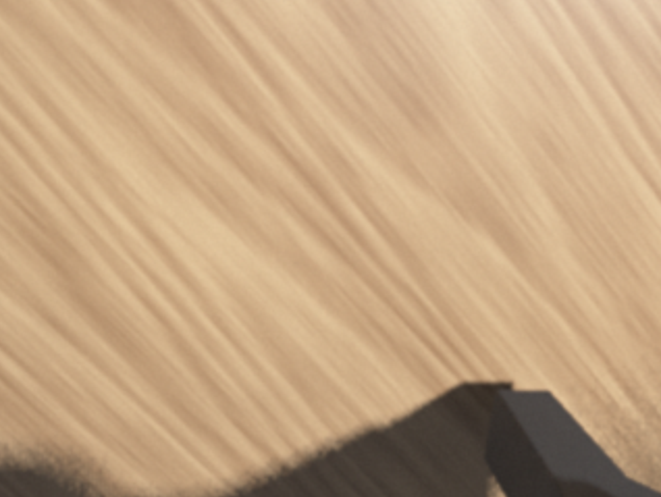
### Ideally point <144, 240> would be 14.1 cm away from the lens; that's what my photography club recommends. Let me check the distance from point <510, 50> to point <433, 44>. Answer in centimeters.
about 1.1 centimeters

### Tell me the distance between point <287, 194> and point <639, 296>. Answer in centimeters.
about 5.9 centimeters

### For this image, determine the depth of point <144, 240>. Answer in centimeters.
about 12.5 centimeters

